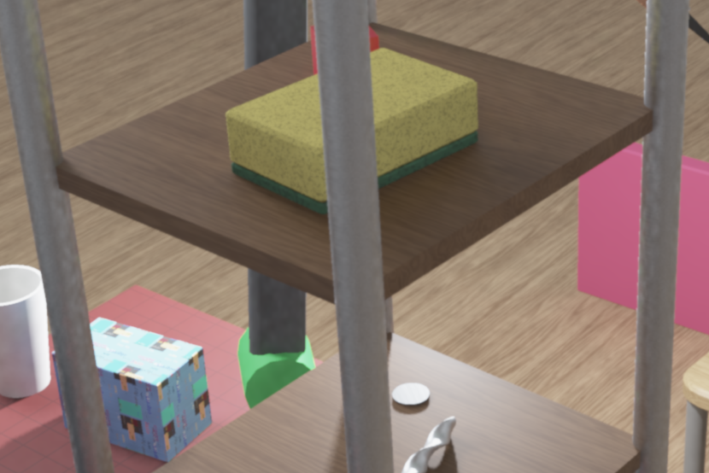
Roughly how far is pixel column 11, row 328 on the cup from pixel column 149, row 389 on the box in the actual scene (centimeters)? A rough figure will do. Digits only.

17

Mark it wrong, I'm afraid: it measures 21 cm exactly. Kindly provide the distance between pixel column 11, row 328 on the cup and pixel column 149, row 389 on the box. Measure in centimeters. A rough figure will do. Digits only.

21

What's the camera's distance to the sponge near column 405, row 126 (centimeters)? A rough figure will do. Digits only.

99

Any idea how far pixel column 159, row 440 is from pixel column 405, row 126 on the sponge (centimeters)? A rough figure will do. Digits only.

83

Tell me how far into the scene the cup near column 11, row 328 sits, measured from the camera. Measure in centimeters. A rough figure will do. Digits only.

181

